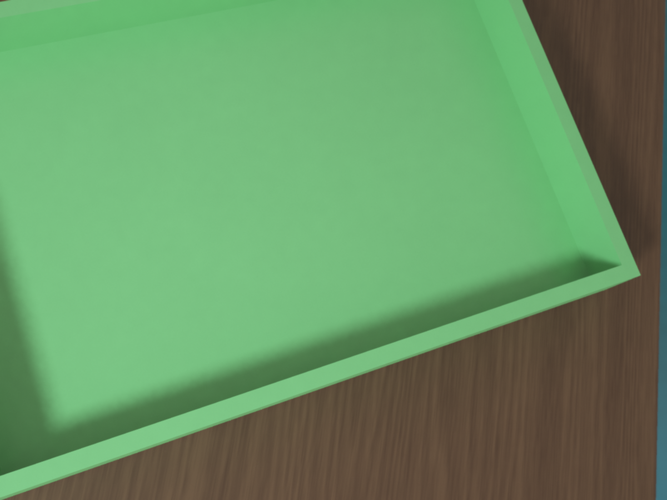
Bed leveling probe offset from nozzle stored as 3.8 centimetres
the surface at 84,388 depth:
33.2 centimetres
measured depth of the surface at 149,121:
37 centimetres
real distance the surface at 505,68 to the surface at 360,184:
10.5 centimetres
